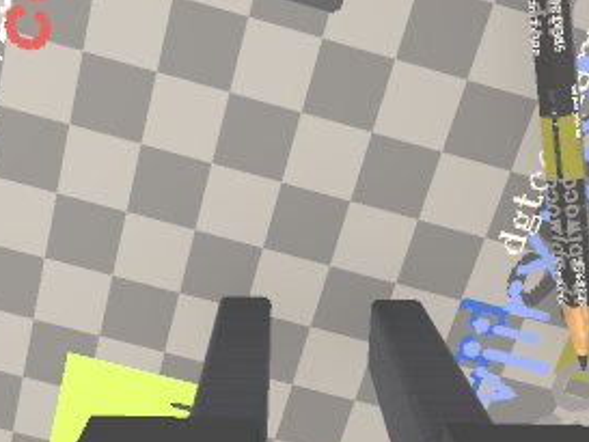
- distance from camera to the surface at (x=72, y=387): 150 mm
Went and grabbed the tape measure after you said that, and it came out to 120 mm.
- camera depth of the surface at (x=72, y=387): 120 mm
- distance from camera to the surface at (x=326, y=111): 106 mm
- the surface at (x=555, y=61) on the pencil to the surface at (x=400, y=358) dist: 52 mm
